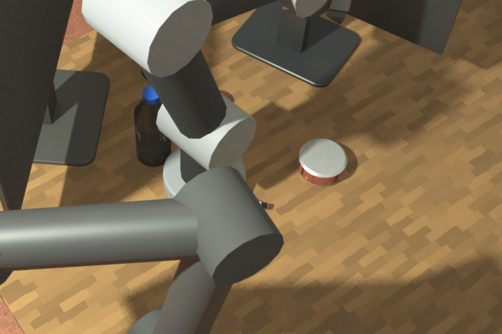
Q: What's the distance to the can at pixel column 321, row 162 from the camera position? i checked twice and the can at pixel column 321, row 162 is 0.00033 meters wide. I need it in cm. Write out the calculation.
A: 0.00033 meters can't be right, so I'll go by the picture.
Real size ~ 8.4 cm
Edge pixels: (298, 155), (345, 168)
Size in pixels = sqrt((345 - 298)**2 + (168 - 155)**2) = 49 px
Focal length ~ 820 px
Distance from the camera = focal length * real size / size in pixels = 820 * 8.4 / 49 = 140.6 cm
